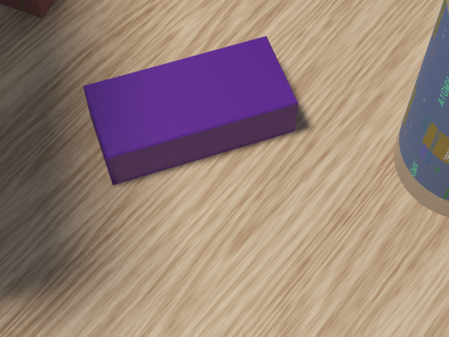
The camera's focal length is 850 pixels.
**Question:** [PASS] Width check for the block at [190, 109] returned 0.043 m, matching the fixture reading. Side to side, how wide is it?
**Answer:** 0.043 m

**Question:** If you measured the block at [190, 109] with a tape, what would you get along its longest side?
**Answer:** 0.082 m

